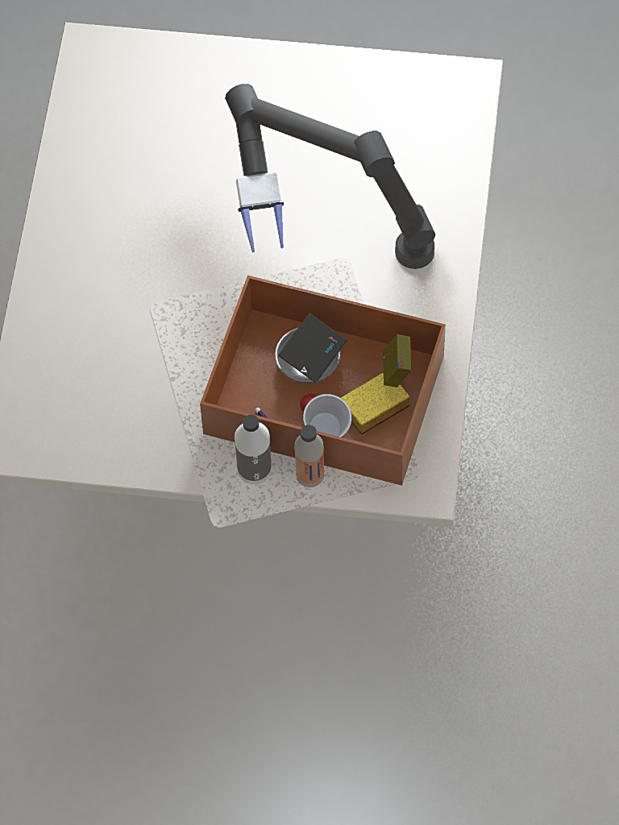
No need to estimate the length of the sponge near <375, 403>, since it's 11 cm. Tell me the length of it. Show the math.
Real size = 11.0 cm (from the question)
Answer: 11.0 cm
